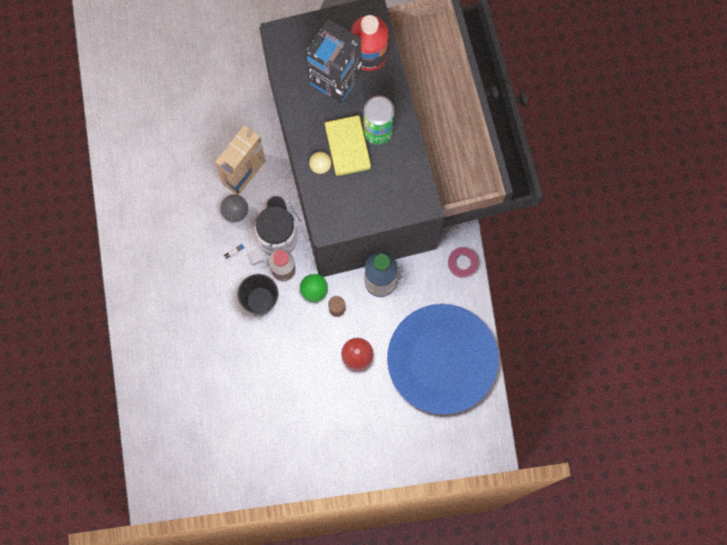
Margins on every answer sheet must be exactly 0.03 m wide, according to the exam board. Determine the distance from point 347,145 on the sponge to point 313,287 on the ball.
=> 0.34 m.
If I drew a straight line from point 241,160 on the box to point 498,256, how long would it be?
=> 1.16 m.
